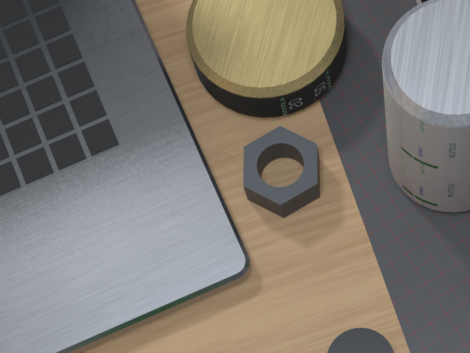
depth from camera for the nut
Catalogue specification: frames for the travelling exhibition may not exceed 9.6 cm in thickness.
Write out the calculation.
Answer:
Real size ~ 3.9 cm
Edges: (243, 172), (319, 172)
Size in the image = 319 - 243 = 76 px
Focal length ~ 1530 px
Distance from the camera = focal length * real size / size in the image = 1530 * 3.9 / 76 = 78.5 cm
